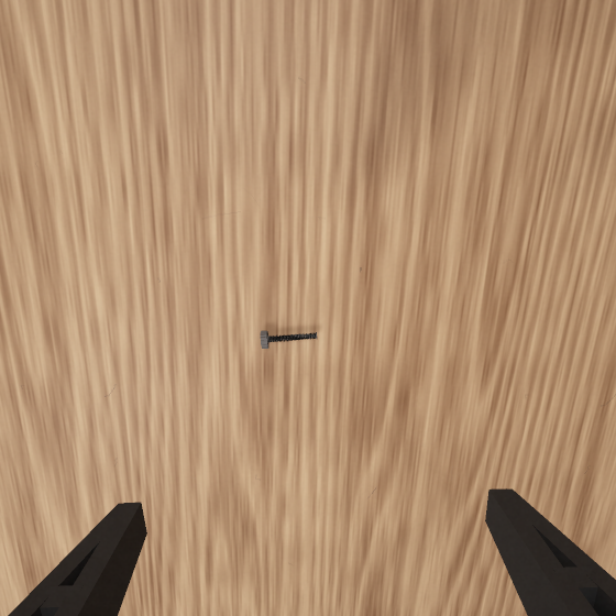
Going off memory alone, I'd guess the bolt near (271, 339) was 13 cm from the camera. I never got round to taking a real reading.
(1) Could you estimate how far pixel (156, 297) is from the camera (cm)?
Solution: 17
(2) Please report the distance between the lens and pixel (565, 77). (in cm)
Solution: 15
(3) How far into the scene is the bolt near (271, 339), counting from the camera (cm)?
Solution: 17
